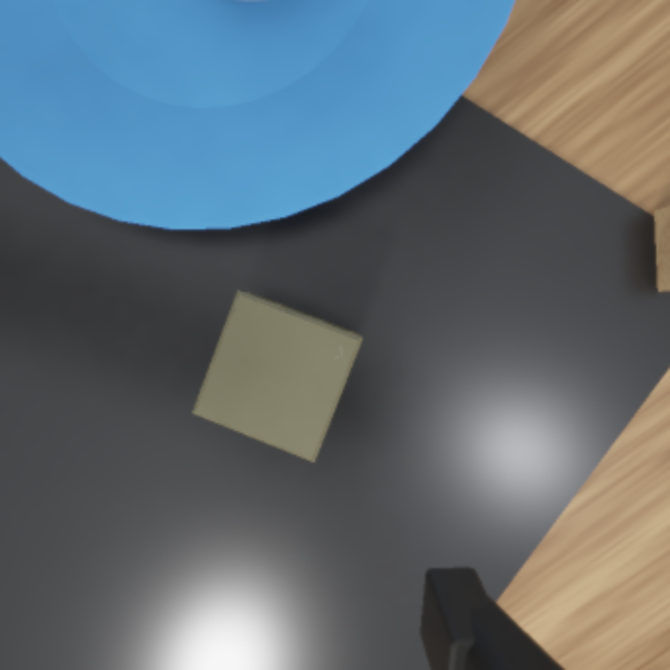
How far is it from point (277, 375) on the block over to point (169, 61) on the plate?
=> Roughly 14 centimetres
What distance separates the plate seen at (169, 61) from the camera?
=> Roughly 24.4 centimetres
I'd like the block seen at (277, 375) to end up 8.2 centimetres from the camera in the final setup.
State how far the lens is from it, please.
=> Roughly 20.5 centimetres
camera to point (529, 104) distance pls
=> Roughly 24.8 centimetres
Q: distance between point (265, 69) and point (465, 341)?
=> Roughly 13.6 centimetres
